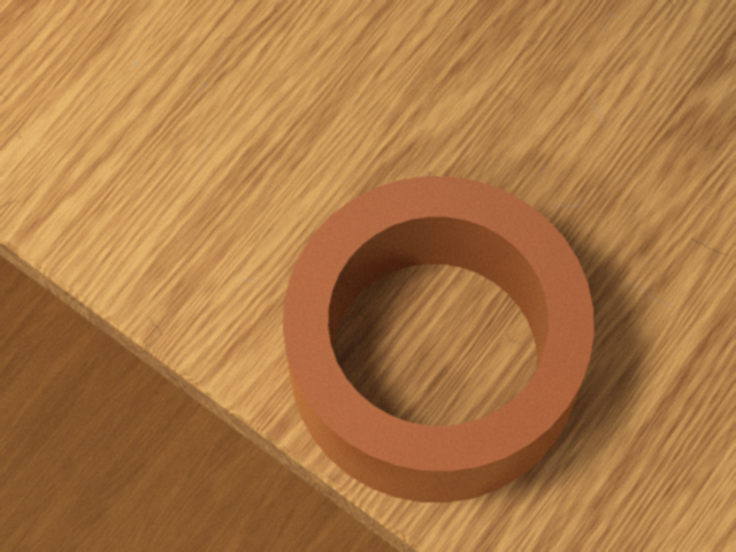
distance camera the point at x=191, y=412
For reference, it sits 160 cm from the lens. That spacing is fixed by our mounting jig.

160 cm

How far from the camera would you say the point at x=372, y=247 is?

about 63.2 cm

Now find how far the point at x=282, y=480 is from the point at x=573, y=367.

about 99.4 cm

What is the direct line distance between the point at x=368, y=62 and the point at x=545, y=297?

about 13.8 cm

